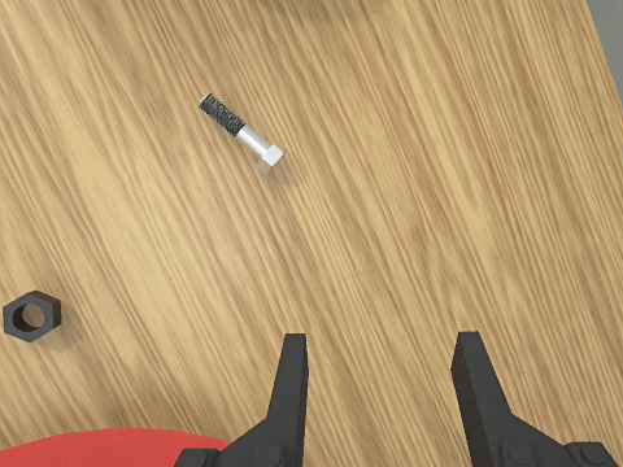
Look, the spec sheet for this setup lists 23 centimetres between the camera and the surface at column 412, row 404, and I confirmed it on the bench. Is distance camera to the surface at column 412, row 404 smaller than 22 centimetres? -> Nope.
